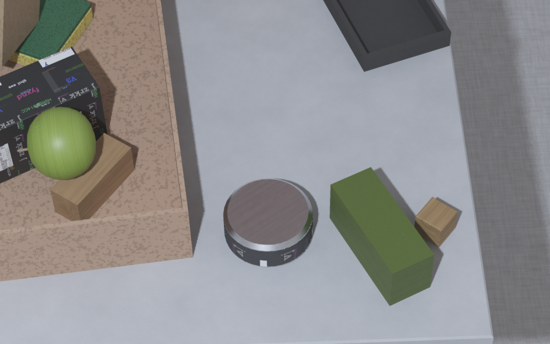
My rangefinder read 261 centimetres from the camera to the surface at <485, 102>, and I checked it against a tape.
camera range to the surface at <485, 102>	261 centimetres
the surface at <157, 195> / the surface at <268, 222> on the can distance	14 centimetres
